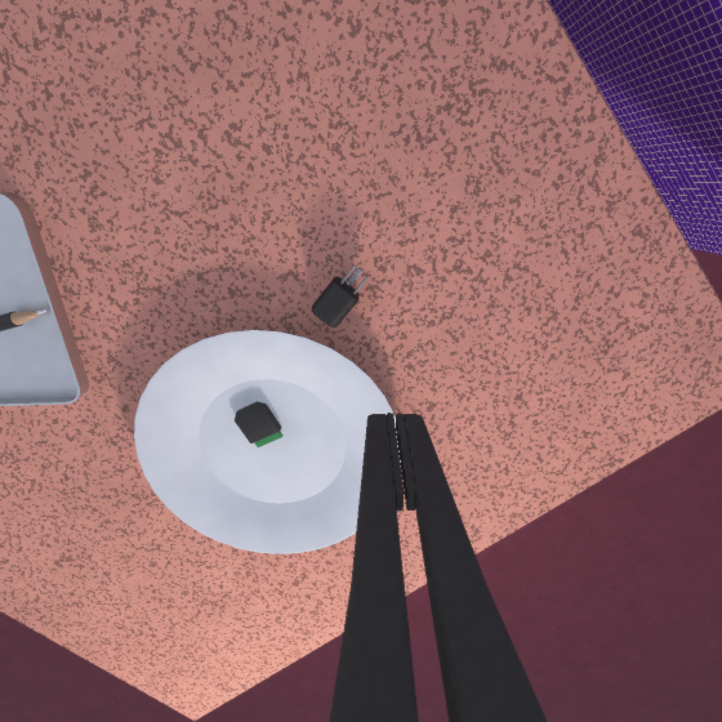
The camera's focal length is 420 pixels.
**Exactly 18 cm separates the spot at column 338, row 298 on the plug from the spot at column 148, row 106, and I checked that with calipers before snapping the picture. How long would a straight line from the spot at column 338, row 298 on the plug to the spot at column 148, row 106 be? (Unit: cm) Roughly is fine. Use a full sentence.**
The Euclidean distance from the spot at column 338, row 298 on the plug to the spot at column 148, row 106 measures 18 cm.

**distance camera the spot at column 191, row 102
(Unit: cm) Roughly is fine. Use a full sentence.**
The distance between the lens and the spot at column 191, row 102 is 28 cm.

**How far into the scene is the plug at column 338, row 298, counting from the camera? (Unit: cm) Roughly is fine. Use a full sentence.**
The z-distance from the camera to the plug at column 338, row 298 is 31 cm.

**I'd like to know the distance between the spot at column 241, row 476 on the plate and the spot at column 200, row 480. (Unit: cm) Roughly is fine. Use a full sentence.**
Between the spot at column 241, row 476 on the plate and the spot at column 200, row 480, the distance is 4 cm.

